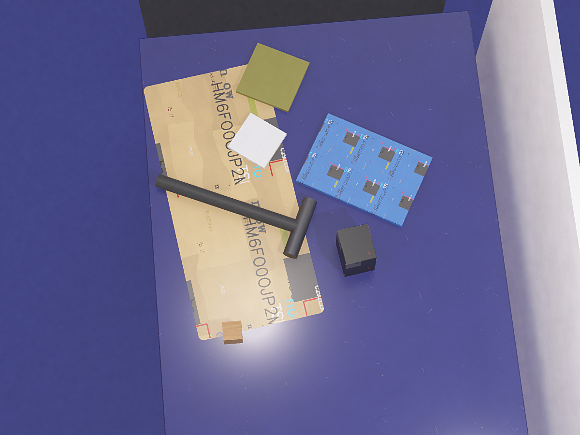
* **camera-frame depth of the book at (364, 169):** 2.6 metres
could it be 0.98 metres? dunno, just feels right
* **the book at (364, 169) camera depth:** 2.6 metres
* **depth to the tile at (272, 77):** 2.66 metres
